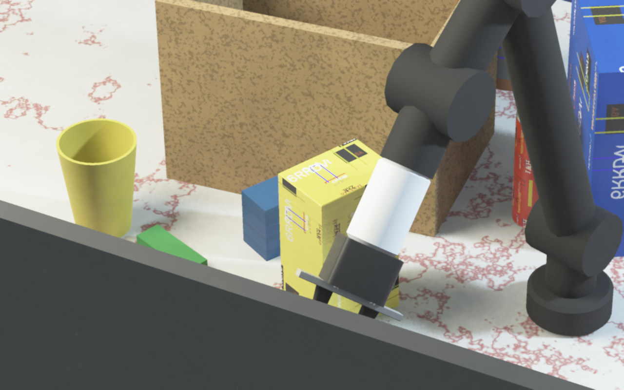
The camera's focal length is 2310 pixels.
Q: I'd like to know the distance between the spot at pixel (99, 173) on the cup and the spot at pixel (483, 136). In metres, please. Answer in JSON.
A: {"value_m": 0.4}
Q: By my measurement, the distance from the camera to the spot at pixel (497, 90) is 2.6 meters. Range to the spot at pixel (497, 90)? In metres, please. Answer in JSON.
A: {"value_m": 2.6}
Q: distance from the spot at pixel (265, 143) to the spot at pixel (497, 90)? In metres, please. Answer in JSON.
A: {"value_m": 0.3}
